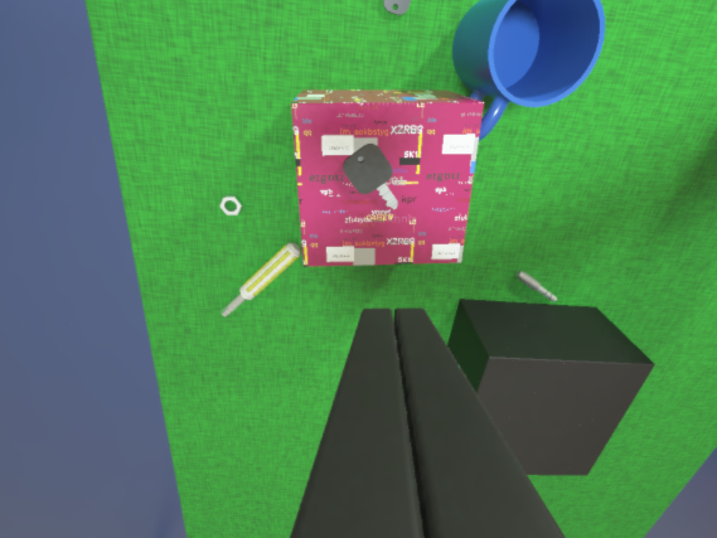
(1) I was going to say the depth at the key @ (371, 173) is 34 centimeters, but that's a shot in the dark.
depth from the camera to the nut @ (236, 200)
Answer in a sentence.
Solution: Along the camera's viewing axis, the nut @ (236, 200) is 33.4 centimeters out.
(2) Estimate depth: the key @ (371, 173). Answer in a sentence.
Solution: The range from the camera to the key @ (371, 173) is 24.3 centimeters.
